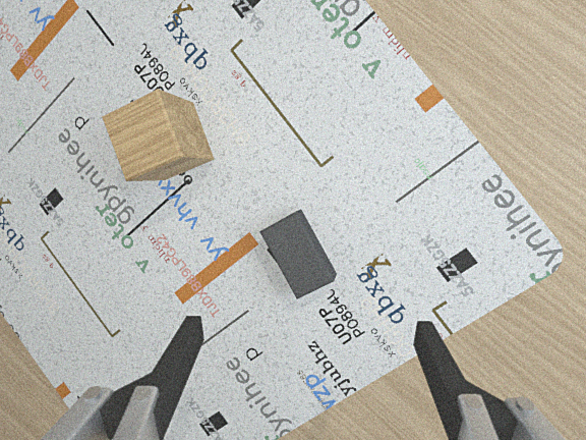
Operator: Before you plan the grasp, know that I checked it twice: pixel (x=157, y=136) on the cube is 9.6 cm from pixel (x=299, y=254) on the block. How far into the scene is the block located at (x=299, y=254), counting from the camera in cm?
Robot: 18.7 cm
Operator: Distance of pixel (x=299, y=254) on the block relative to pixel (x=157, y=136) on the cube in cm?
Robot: 9.6 cm
